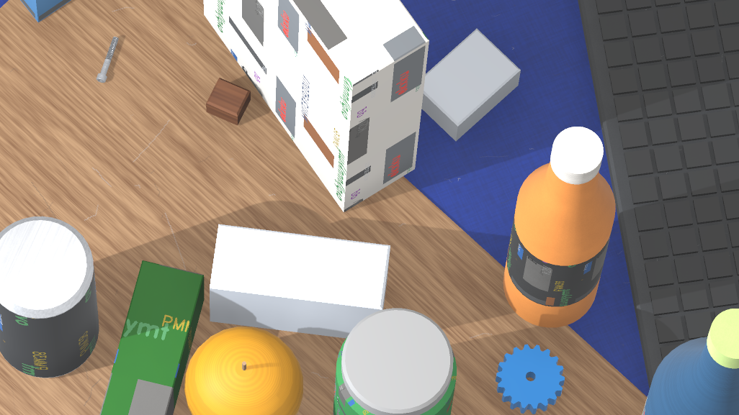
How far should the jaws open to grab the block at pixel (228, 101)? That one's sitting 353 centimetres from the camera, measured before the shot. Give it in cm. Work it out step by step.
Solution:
Depth = 353.0 cm (from the question)
Edges: (211, 94), (246, 109)
Span in the image = √((246 - 211)² + (109 - 94)²) = 38 px
Focal length ≈ 4310 px
Real span = depth × span in the image / focal length = 353.0 × 38 / 4310 = 3.1 cm
